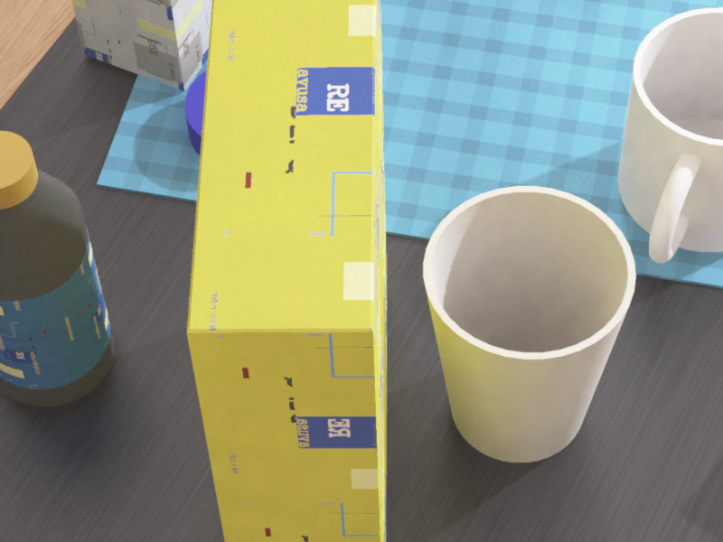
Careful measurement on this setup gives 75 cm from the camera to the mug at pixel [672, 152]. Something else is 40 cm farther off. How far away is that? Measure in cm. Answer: 115 cm
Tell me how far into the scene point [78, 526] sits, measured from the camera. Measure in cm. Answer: 72.7 cm
